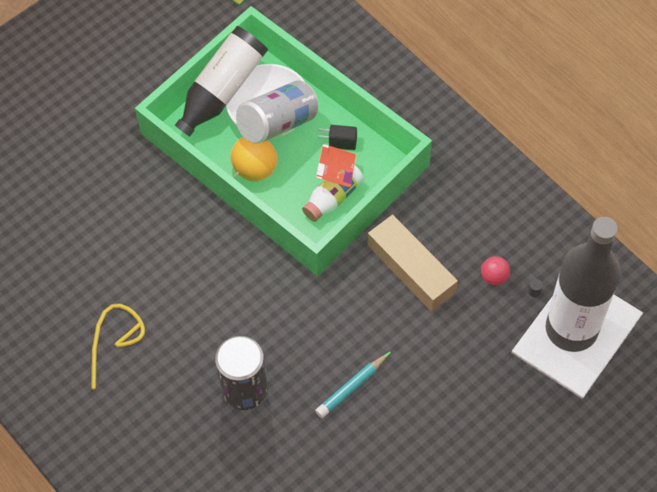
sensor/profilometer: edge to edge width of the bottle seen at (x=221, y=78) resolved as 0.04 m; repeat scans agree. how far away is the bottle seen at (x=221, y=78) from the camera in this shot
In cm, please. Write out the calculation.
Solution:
True span ≈ 4.0 cm (given)
Edges: (201, 71), (233, 95)
Span in the image = √((233 − 201)² + (95 − 71)²) = 40 px
Focal length ≈ 1450 px
Distance from the camera = focal length × true span / span in the image = 1450 × 4.0 / 40 = 145.0 cm
